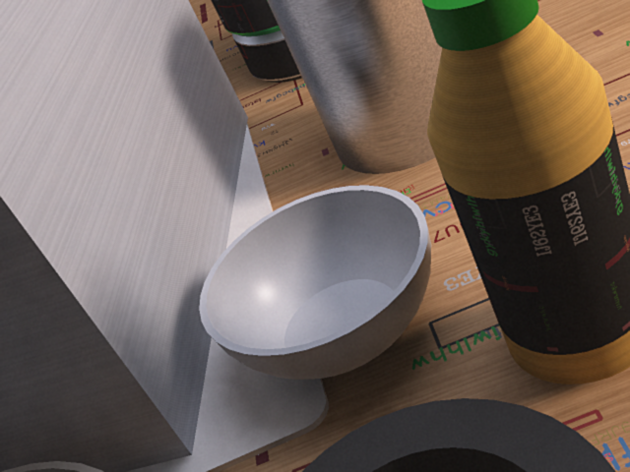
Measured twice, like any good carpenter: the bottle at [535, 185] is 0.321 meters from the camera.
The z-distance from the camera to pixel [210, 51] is 0.649 meters.
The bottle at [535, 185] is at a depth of 0.321 meters.
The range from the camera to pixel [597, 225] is 0.336 meters.
